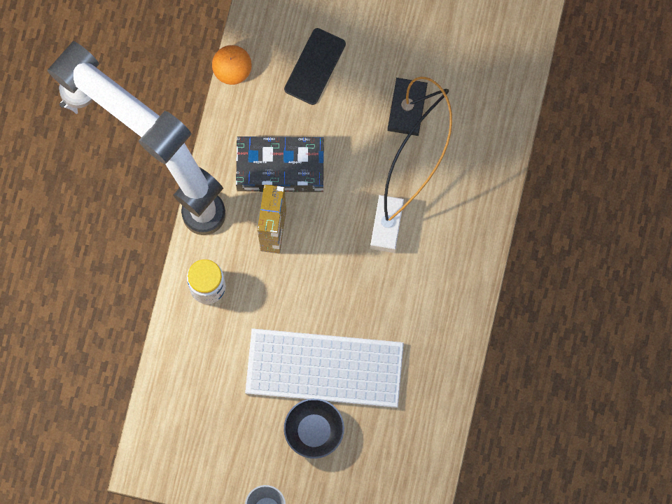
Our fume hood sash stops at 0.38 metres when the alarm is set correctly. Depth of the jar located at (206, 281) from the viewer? 4.39 metres.
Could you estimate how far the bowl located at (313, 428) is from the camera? 4.44 metres.
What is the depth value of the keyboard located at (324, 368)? 4.45 metres.
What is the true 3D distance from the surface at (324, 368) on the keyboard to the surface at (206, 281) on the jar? 0.29 metres.
